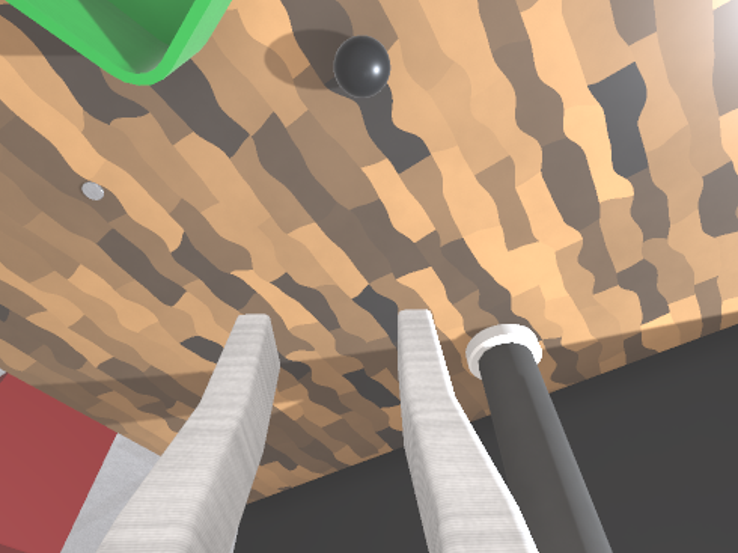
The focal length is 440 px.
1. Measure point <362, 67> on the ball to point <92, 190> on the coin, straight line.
10.9 in.
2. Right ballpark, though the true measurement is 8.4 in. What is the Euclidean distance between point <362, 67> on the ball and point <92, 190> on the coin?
8.4 in.
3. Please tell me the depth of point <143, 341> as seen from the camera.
16.3 in.
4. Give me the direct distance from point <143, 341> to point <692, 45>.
18.7 in.
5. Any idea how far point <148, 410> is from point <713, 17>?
22.6 in.
